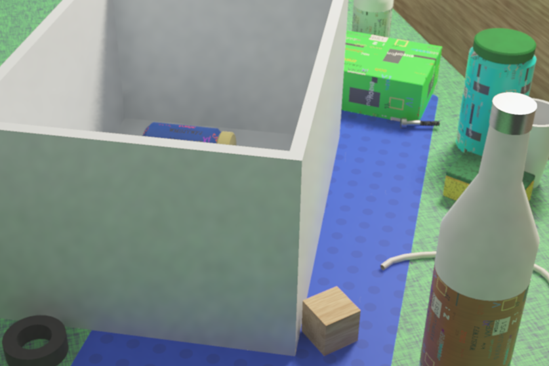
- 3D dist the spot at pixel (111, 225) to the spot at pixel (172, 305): 4 in
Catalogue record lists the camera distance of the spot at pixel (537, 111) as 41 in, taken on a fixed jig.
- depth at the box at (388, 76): 45 in
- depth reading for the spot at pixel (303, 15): 41 in
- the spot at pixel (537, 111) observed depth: 41 in
